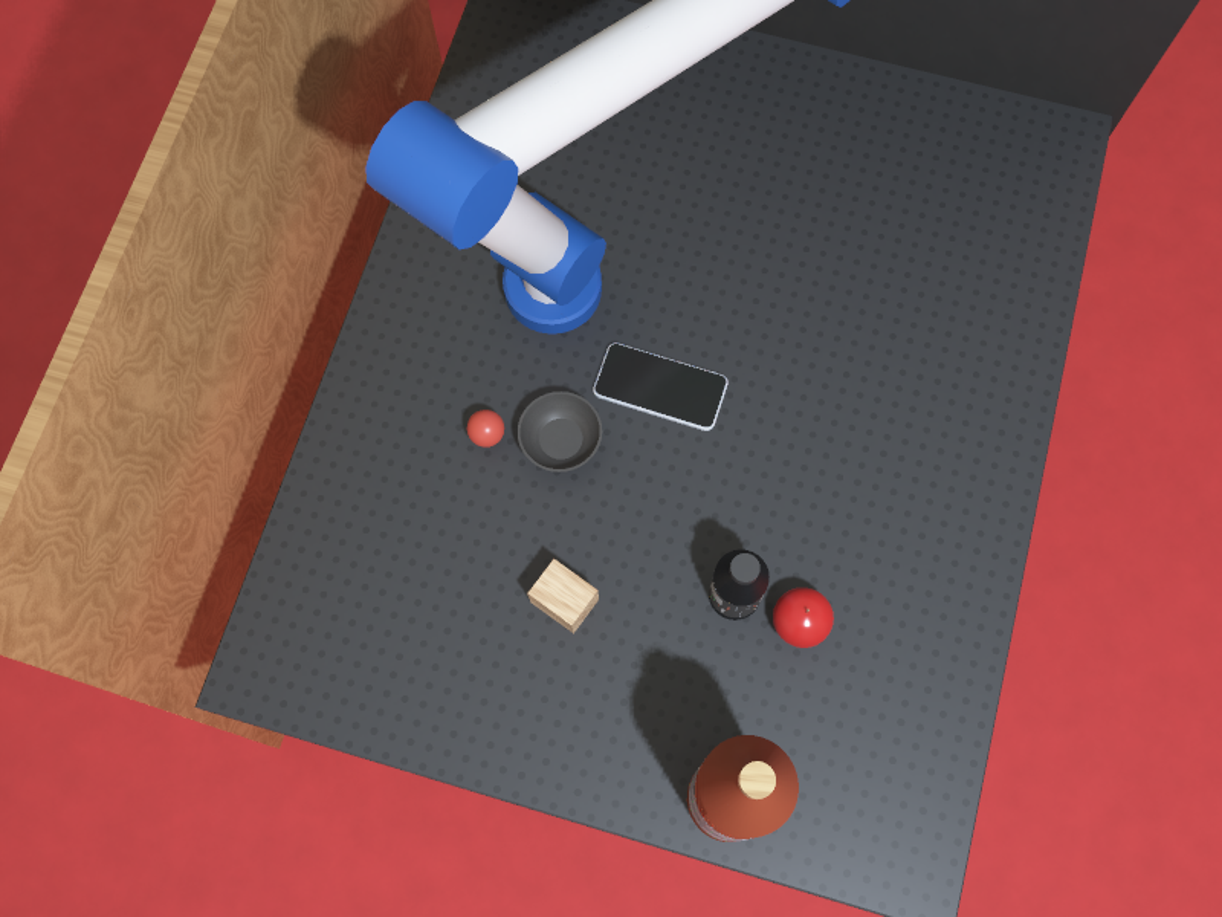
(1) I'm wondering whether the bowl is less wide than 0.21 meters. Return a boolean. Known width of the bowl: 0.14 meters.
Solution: true
